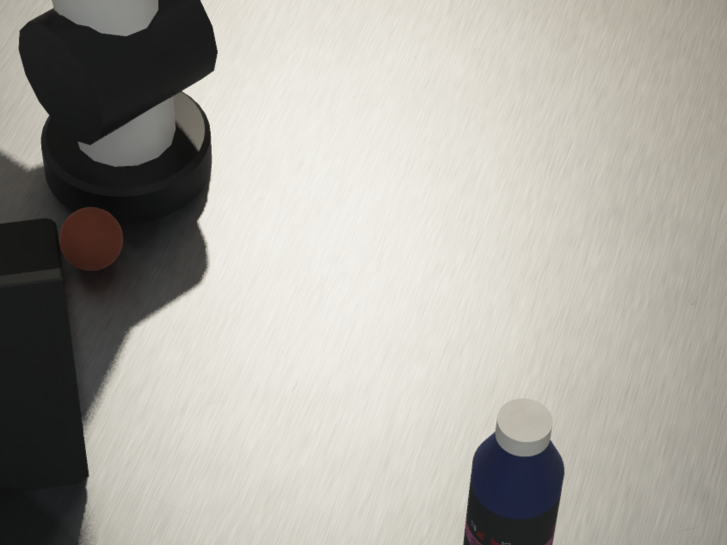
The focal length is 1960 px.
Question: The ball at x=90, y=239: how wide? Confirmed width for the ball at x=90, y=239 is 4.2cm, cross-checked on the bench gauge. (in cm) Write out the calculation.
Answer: True size ≈ 4.2 cm, as given
There's nothing to calculate: the width is 4.2 cm.
